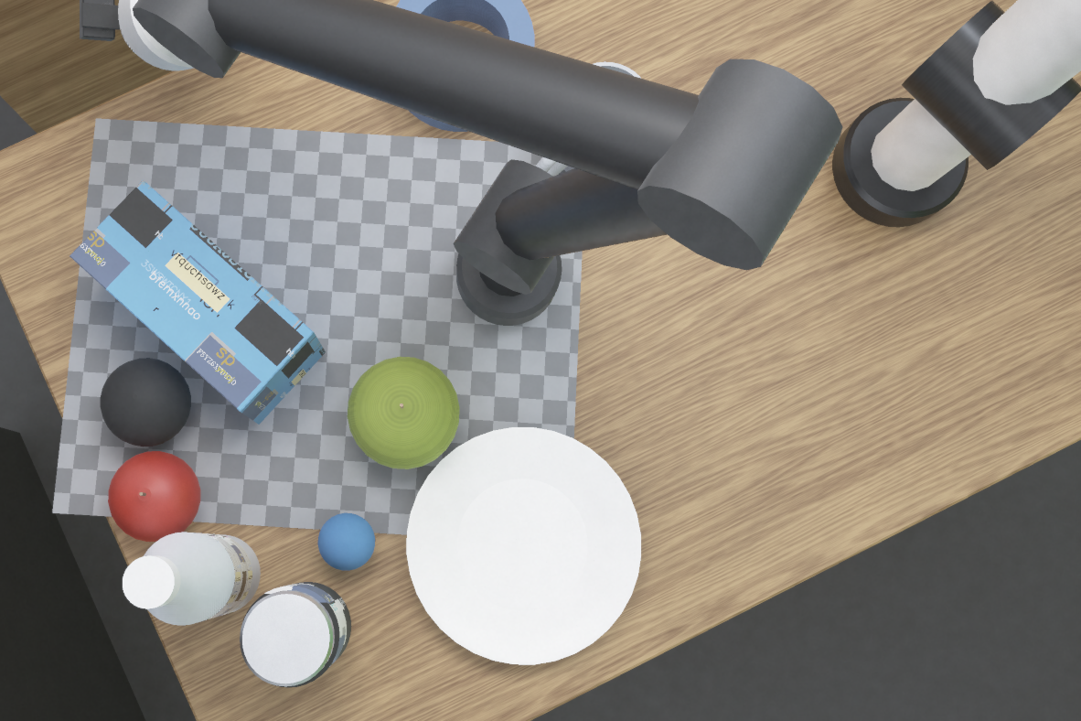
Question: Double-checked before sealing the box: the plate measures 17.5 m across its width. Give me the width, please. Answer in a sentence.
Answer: I think there's been a mix-up: it looks like 17.5cm, not 17.5 m.

